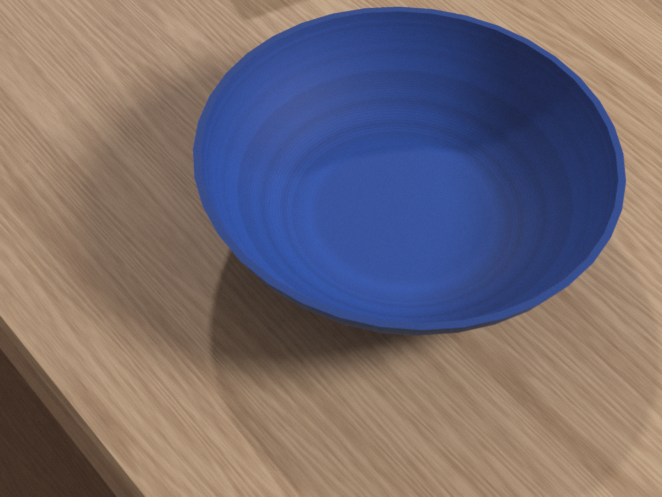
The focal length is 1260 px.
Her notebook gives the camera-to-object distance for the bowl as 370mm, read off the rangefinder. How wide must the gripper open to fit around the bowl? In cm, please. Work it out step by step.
Depth = 37.0 cm (as stated)
Edges: (193, 154), (625, 187)
Apparent size = √((625 − 193)² + (187 − 154)²) = 433 px
Real size = depth × apparent size ÷ focal length = 37.0 × 433 ÷ 1260 = 12.7 cm
